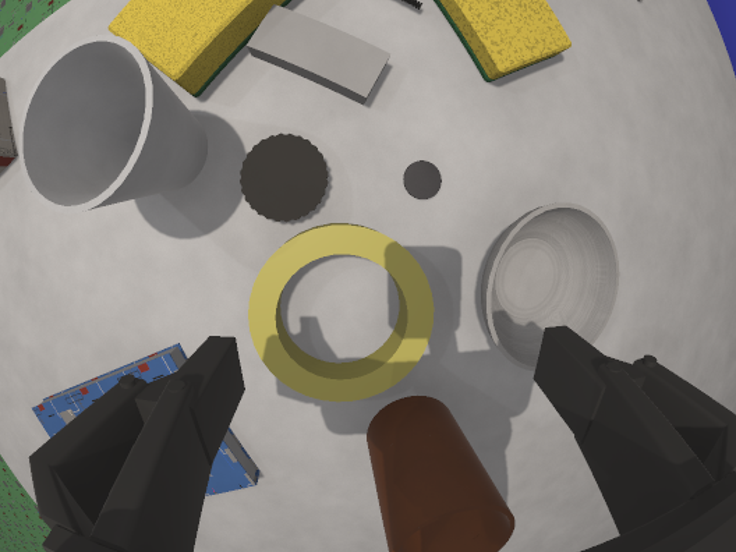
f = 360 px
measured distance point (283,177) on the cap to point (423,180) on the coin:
84 millimetres.
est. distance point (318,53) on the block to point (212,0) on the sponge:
71 millimetres.
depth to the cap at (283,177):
192 millimetres.
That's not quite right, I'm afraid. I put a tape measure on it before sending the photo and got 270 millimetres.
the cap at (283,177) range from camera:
270 millimetres.
